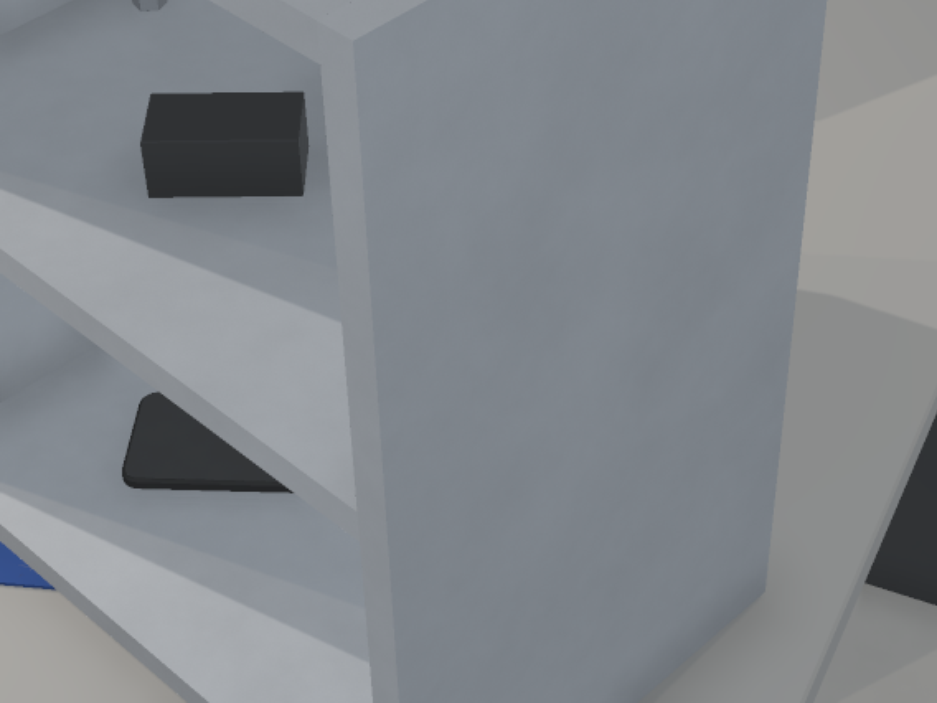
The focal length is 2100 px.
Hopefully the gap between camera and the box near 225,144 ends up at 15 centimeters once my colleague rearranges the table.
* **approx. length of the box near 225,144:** 8 centimeters.
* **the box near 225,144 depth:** 97 centimeters.
